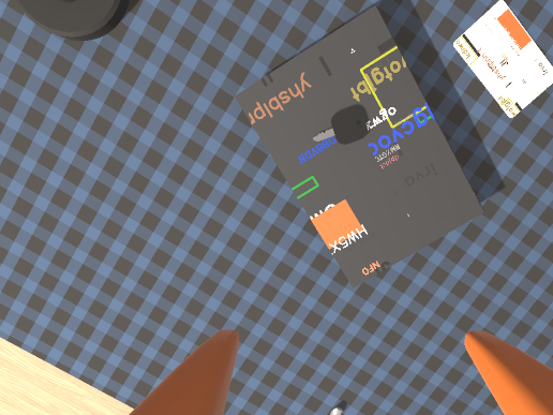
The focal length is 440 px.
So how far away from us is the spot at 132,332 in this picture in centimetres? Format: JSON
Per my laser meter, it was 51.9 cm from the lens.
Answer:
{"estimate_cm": 51.9}
